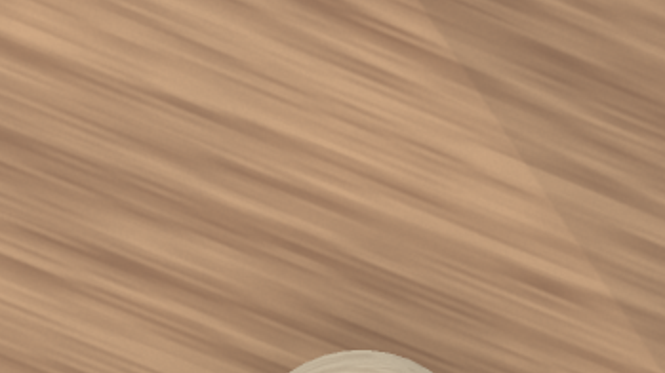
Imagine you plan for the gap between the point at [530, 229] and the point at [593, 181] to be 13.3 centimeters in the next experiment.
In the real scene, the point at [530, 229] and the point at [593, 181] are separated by 1.7 centimeters, point to point.
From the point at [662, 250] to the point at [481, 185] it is 4.2 centimeters.
